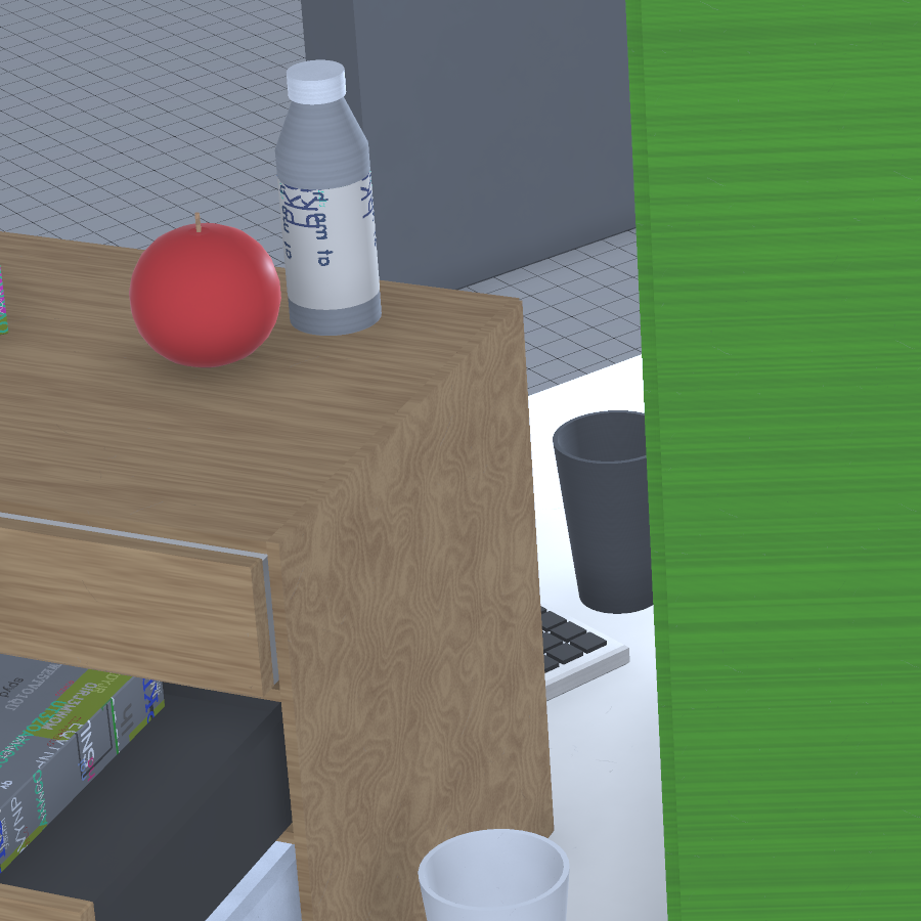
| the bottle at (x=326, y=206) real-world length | 0.15 m. |
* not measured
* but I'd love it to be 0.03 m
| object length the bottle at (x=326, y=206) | 0.15 m. |
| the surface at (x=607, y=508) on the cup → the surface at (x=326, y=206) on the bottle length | 0.45 m. |
